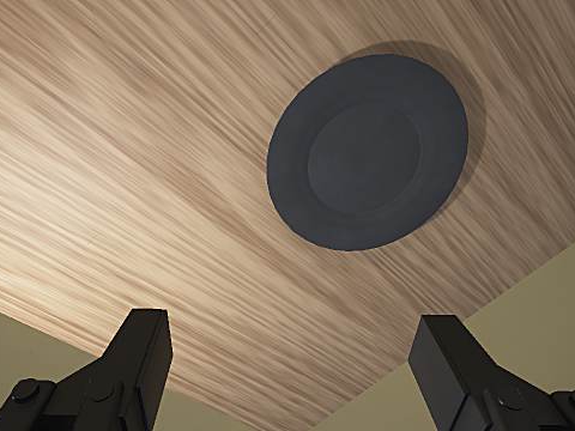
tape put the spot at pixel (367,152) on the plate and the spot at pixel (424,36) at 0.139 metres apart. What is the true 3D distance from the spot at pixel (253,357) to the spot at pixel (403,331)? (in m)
It comes to 0.261 metres.
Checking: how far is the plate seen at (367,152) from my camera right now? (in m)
The depth is 0.455 metres.
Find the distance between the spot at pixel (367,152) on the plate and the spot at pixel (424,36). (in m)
It comes to 0.139 metres.
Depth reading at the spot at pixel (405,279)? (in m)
It's 0.572 metres away.
